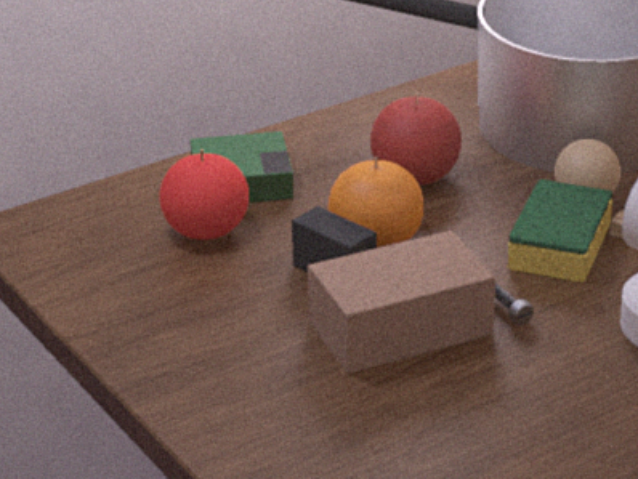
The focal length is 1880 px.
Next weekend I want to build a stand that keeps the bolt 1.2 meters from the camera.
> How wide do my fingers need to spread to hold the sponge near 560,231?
0.07 meters
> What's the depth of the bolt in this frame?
1.46 meters
